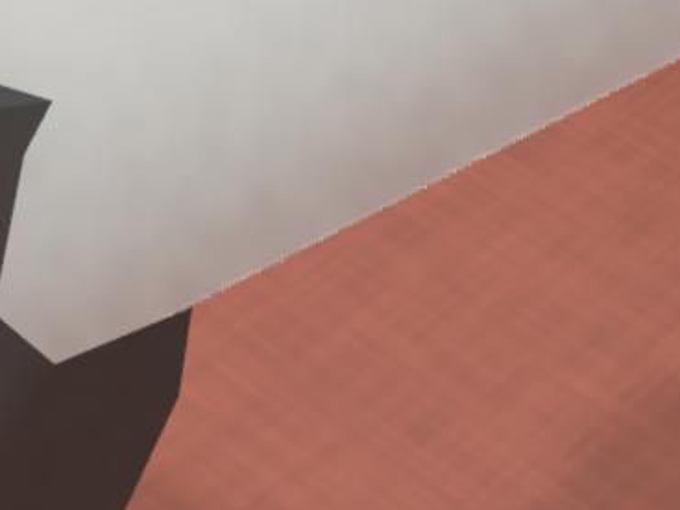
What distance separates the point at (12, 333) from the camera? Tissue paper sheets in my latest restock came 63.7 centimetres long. 25.2 centimetres
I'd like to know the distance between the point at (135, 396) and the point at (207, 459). 21.9 centimetres
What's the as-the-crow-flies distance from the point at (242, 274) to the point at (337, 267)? 26.1 centimetres
